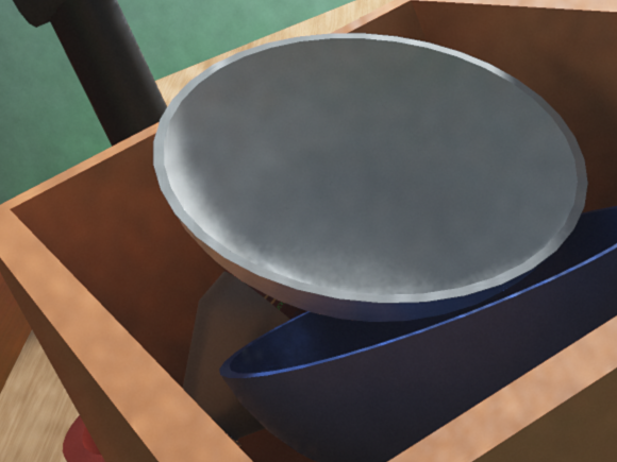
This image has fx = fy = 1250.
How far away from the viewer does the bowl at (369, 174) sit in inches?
16.3 inches

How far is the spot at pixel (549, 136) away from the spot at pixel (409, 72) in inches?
2.2 inches

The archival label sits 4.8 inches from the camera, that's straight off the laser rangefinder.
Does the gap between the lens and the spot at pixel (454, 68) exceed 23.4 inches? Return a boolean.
false

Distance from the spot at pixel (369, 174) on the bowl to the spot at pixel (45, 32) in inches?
116 inches

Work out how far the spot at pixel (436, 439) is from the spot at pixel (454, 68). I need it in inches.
9.1 inches

